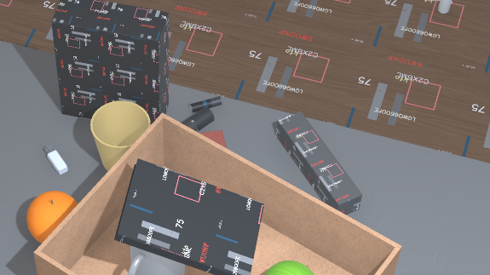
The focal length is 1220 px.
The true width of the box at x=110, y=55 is 0.17 m.
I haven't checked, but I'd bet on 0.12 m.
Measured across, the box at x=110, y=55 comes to 0.17 m.
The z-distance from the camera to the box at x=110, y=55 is 1.79 m.
